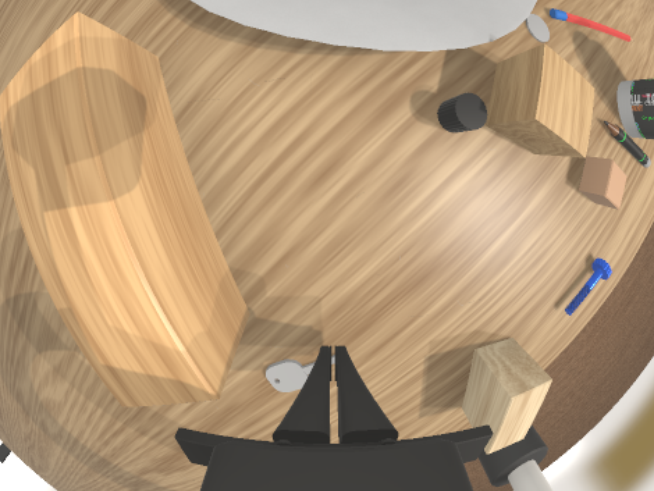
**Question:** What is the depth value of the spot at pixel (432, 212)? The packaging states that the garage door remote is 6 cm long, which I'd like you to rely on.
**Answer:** approximately 14 cm

